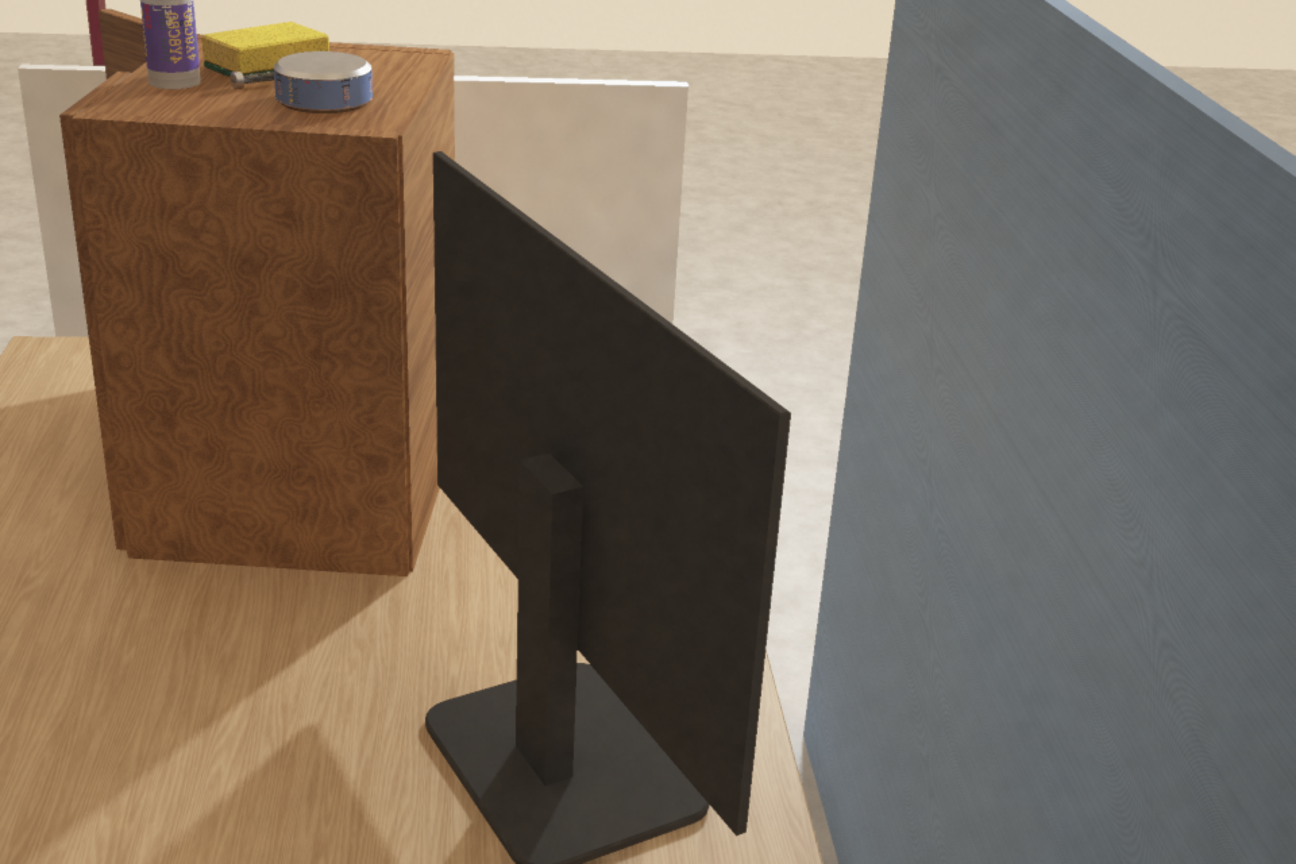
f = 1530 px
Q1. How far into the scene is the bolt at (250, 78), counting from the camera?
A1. 139.6 cm

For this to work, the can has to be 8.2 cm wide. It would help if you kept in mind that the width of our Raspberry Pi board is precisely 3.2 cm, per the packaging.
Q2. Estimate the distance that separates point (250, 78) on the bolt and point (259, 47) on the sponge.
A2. 3.9 cm

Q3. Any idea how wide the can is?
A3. 8.3 cm

